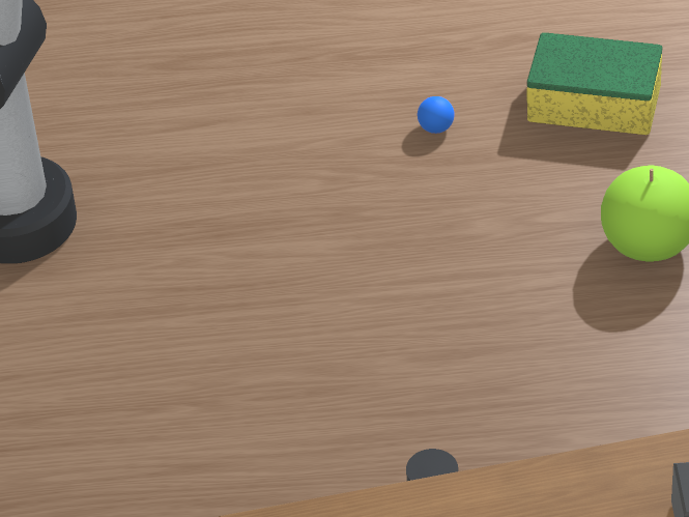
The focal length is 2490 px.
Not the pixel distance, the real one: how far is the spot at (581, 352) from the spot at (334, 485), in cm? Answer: Approx. 20 centimeters.
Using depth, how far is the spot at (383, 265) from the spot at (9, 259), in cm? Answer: Approx. 27 centimeters.
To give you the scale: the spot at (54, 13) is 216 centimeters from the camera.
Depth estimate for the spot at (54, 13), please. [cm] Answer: 216 centimeters.
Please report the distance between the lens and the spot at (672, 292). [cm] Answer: Approx. 188 centimeters.
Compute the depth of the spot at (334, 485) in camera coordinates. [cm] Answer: Approx. 176 centimeters.
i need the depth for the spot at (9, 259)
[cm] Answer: Approx. 193 centimeters.
